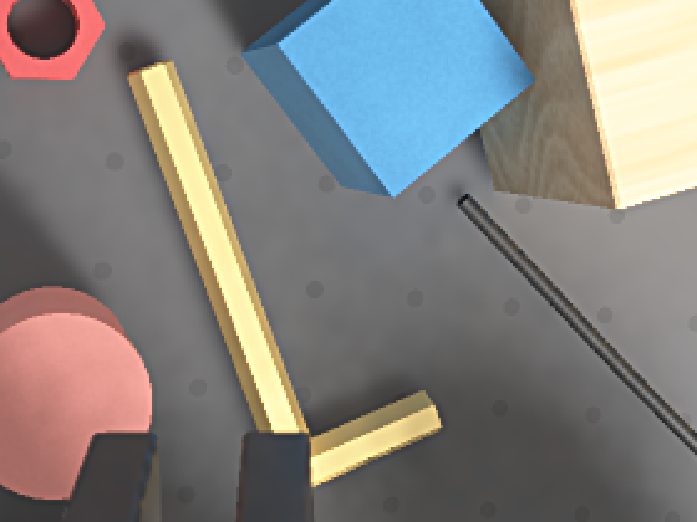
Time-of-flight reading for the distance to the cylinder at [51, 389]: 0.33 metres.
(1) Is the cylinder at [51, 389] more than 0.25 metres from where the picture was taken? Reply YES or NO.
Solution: YES
